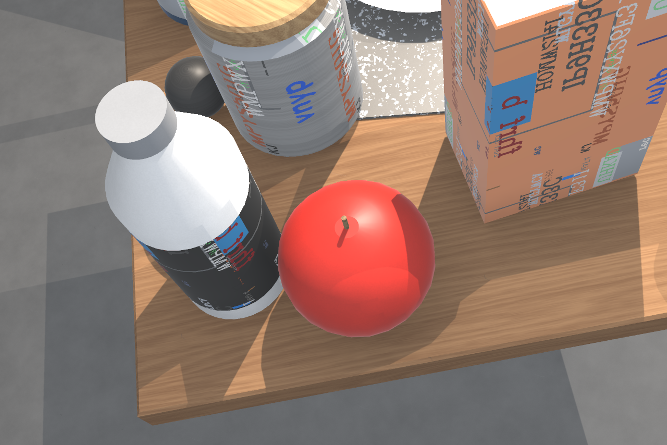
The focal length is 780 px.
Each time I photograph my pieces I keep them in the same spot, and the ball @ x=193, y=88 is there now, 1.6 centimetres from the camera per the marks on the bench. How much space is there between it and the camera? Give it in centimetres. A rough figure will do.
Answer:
That 1.6 centimetres doesn't fit this picture. I'd estimate 48 centimetres.
